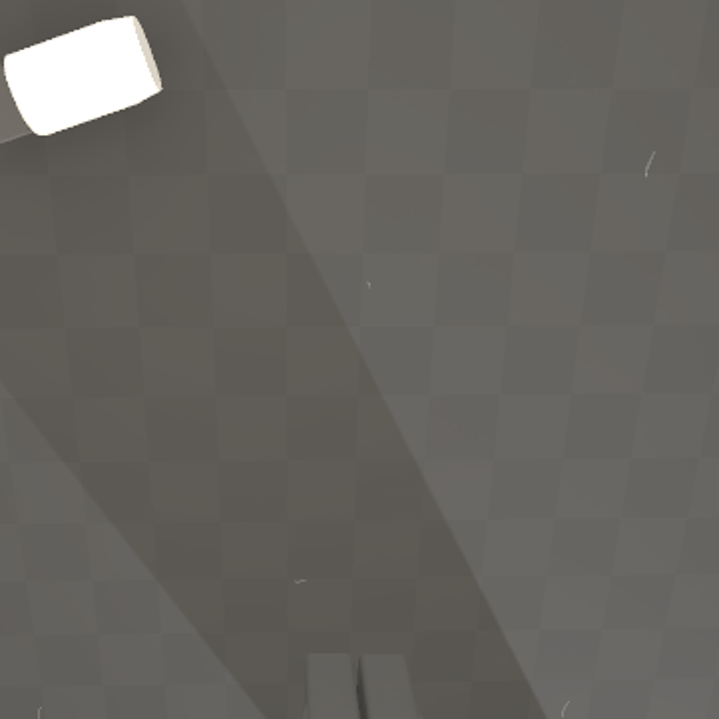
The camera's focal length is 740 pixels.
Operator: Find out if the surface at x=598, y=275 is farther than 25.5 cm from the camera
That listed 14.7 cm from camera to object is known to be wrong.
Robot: no
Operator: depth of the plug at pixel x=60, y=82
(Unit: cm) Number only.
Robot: 14.1
